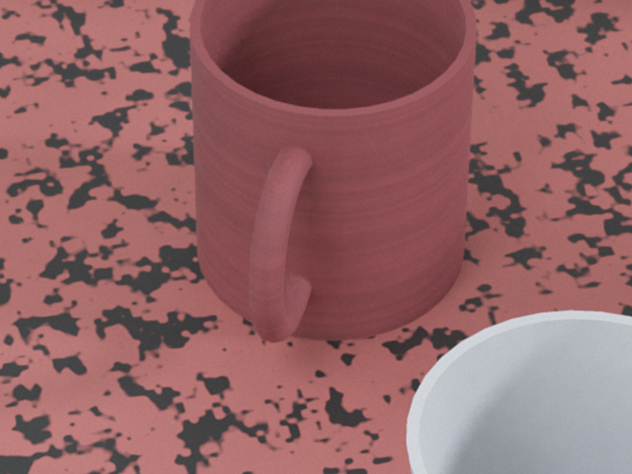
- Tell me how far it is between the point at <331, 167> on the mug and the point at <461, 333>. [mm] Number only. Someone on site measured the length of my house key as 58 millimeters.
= 81
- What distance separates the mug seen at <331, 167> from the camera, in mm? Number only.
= 778
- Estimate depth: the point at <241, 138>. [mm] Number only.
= 783
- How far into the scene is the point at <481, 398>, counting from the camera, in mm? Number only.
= 700
